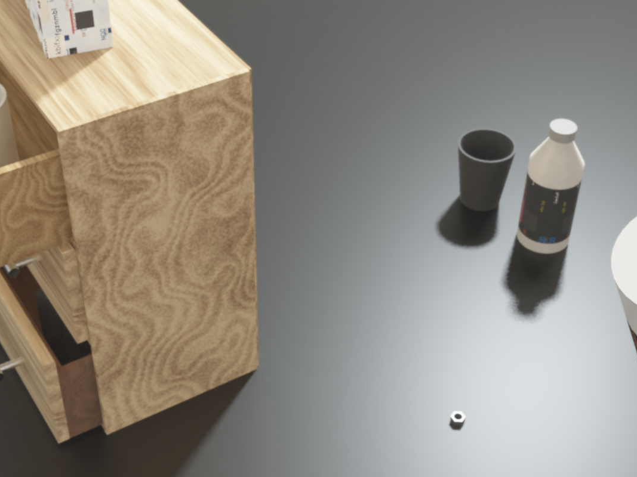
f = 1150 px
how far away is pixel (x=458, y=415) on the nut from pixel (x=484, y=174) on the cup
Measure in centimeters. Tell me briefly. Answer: 34 cm or so.
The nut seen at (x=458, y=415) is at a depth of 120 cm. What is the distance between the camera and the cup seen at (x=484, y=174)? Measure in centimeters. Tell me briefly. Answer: It's 141.7 cm away.
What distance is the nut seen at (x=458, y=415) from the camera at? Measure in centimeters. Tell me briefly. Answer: That's 120 cm.
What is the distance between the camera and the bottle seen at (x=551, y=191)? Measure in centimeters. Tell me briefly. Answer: The camera is 134.3 cm from the bottle seen at (x=551, y=191).
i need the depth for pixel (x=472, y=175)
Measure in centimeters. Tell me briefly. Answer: The depth is 142.6 cm.
